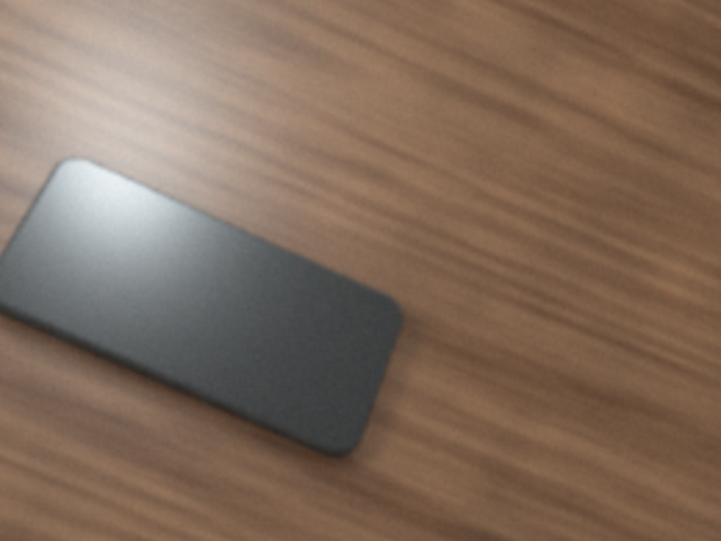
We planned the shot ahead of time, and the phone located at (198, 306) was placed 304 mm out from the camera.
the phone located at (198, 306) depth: 304 mm
